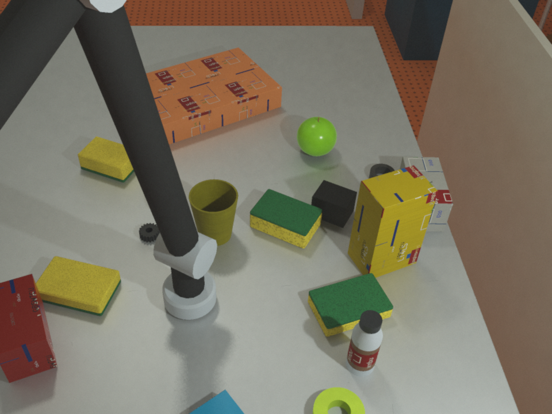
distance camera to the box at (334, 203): 42.5 inches.
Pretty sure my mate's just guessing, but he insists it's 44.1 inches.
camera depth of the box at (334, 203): 42.5 inches.
